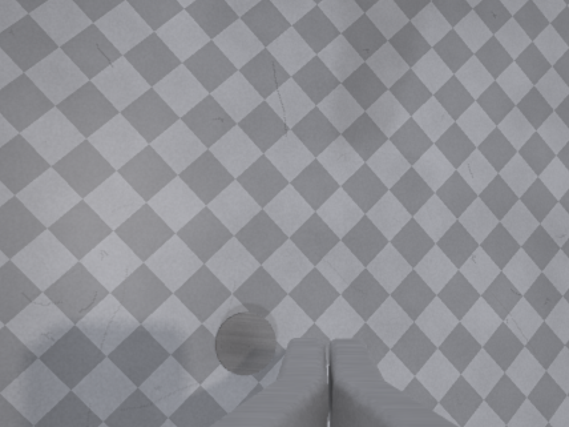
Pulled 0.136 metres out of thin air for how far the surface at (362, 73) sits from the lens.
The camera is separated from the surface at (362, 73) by 0.225 metres.
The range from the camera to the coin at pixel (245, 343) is 0.197 metres.
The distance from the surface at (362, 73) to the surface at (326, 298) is 0.088 metres.
